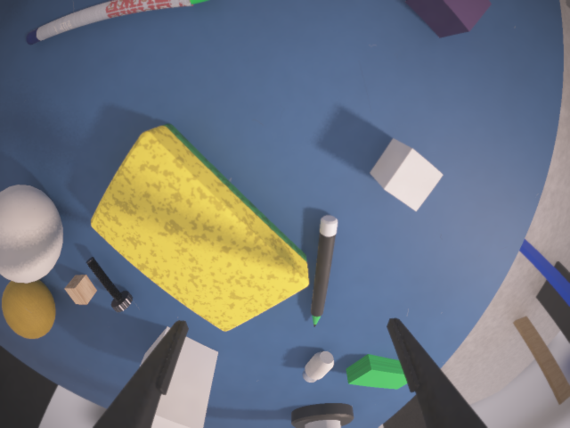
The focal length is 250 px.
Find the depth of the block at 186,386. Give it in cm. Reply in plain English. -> Estimated at 15.2 cm.
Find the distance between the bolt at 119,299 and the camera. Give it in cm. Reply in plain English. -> It's roughly 15.4 cm from the lens.
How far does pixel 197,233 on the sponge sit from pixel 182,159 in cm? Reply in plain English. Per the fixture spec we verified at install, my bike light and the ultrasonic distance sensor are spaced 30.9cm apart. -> About 3.3 cm.
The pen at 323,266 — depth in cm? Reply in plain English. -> Close to 13.6 cm.
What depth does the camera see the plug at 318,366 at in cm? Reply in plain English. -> The plug at 318,366 sits about 17.8 cm away.
